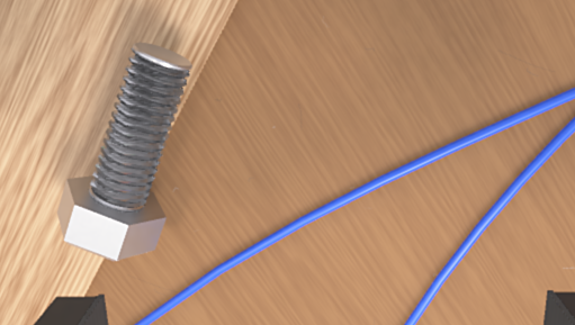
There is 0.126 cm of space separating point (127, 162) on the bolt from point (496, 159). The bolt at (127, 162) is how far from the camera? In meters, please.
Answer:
Looks like 0.206 m.
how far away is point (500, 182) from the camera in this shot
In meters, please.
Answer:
Maybe 0.226 m.
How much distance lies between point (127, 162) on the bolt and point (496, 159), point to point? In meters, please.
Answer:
It looks closer to 0.126 m, so I'd double-check that 0.126 cm.
